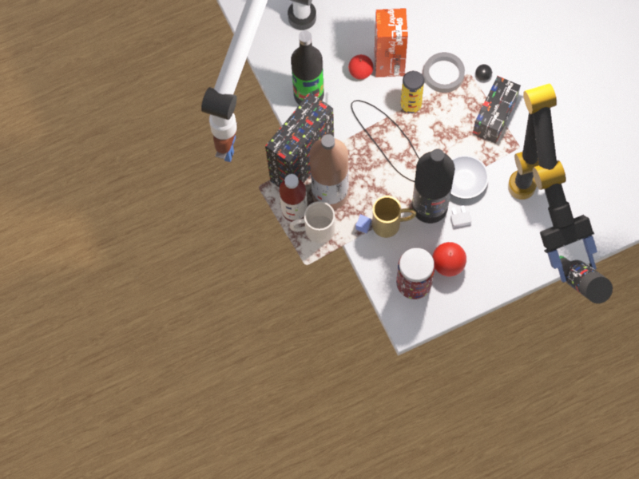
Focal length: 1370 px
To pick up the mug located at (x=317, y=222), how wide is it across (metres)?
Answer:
0.09
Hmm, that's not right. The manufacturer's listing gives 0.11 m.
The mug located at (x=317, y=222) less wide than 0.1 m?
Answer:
No
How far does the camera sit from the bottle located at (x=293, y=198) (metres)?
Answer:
3.97
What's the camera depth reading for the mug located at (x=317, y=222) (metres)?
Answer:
4.13
